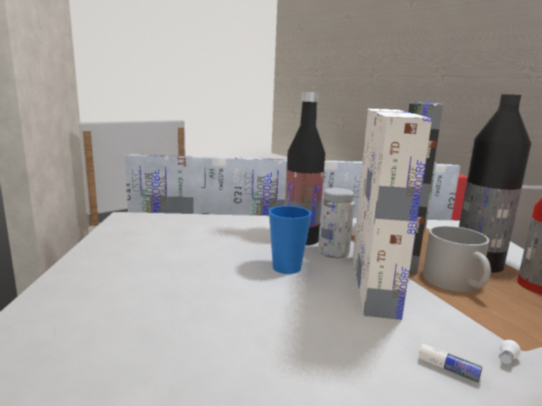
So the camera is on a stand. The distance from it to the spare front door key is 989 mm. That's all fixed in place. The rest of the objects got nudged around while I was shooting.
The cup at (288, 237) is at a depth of 659 mm.
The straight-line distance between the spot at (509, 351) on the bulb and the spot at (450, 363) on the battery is 82 mm.
